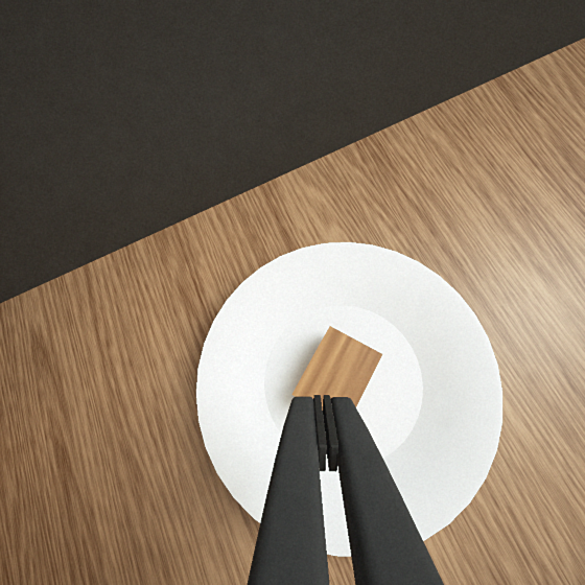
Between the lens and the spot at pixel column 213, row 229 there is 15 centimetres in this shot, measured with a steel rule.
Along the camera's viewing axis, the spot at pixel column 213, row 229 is 15 centimetres out.
